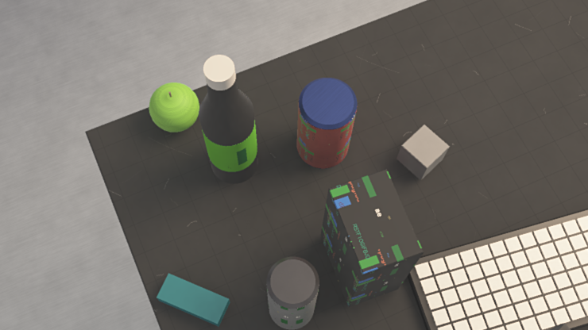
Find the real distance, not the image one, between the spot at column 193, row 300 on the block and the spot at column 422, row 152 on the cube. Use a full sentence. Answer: Measured in 3D, the distance from the spot at column 193, row 300 on the block to the spot at column 422, row 152 on the cube is 32.5 centimetres.
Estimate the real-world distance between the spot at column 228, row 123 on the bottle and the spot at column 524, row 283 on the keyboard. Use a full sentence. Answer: The Euclidean distance from the spot at column 228, row 123 on the bottle to the spot at column 524, row 283 on the keyboard measures 39.4 centimetres.
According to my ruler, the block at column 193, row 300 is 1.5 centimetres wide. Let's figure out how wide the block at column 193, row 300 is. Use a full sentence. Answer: The width across the block at column 193, row 300 works out to 1.5 centimetres.
